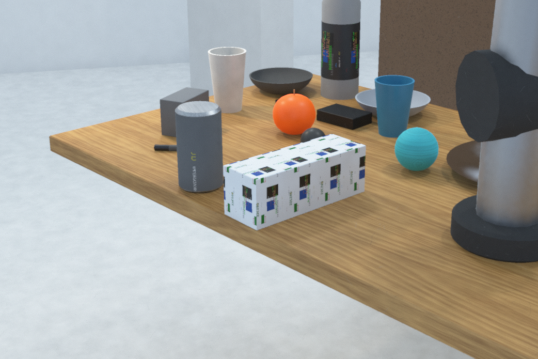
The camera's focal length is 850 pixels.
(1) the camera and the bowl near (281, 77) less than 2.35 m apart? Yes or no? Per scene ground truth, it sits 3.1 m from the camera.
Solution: No
